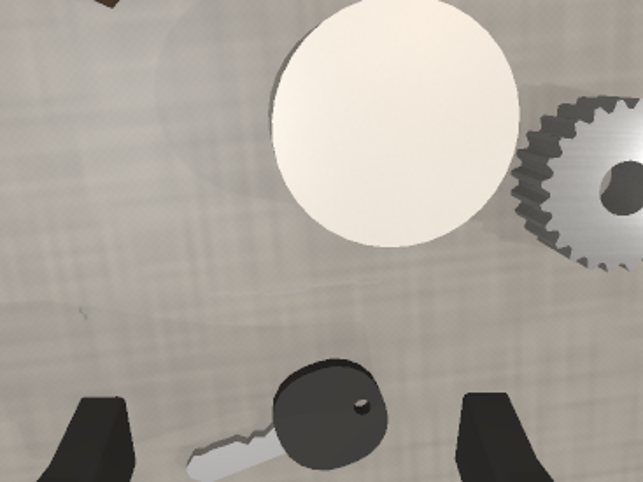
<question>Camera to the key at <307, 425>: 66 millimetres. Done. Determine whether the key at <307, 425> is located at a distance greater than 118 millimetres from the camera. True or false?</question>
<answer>False</answer>
